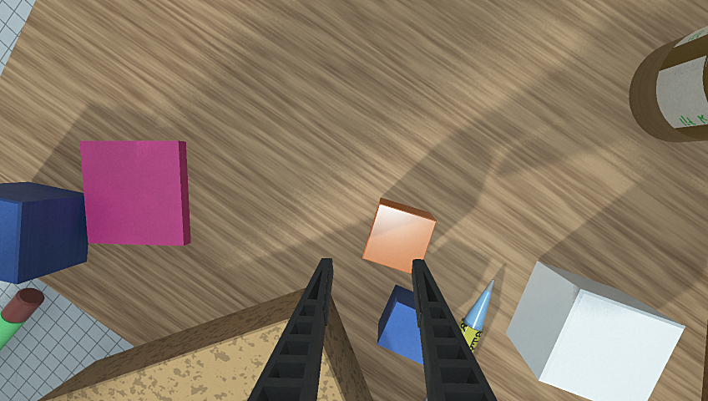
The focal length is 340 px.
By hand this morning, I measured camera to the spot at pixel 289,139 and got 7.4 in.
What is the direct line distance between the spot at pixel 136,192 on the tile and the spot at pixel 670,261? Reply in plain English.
I get 11.3 in.
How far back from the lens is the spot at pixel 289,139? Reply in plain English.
It's 7.4 in away.
